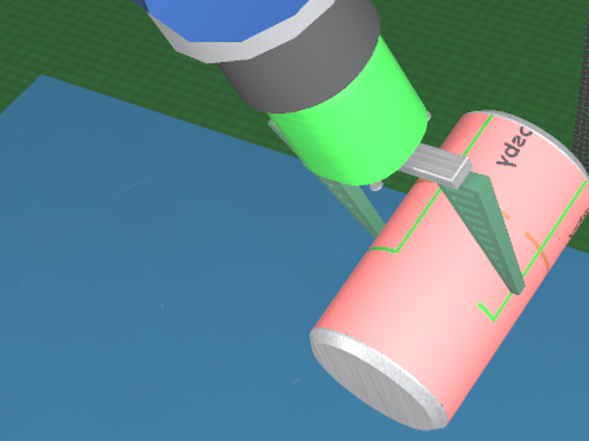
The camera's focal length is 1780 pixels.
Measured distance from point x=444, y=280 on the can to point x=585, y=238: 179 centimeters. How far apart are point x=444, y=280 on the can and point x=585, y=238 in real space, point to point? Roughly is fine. 179 centimeters.
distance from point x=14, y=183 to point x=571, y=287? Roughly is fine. Roughly 42 centimeters.
